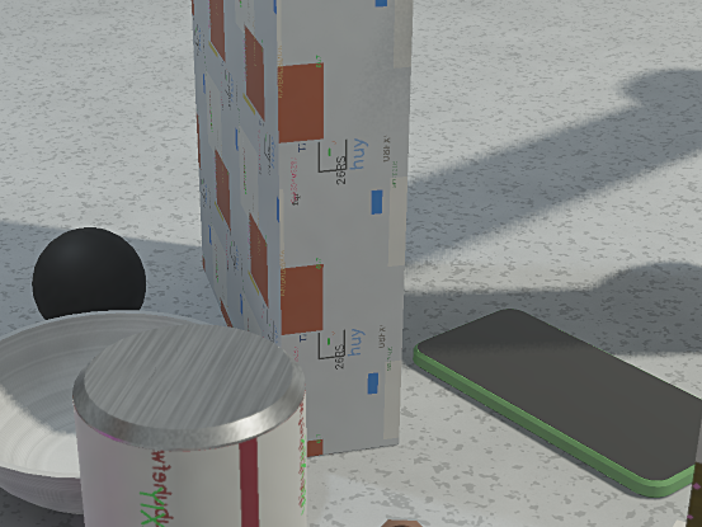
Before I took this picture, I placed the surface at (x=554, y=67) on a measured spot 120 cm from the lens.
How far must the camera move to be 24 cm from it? 96 cm.
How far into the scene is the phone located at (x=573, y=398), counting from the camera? 67.1 cm.
